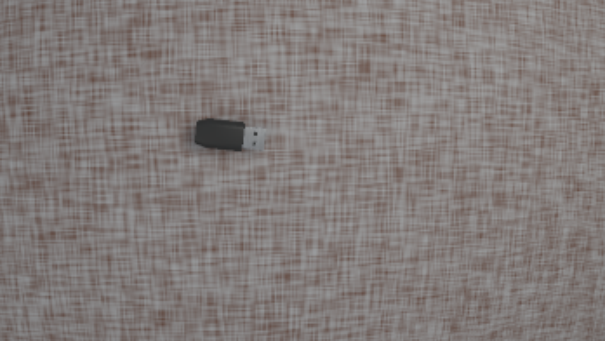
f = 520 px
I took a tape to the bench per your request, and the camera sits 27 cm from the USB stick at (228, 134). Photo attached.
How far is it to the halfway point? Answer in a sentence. That would be 13.5 cm.
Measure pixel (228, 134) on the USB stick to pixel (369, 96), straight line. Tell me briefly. Straight line: 8.3 cm.
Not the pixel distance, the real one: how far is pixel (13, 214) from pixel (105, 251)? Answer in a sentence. It comes to 5.9 cm.
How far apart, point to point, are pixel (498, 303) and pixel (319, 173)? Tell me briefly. Straight line: 15.5 cm.
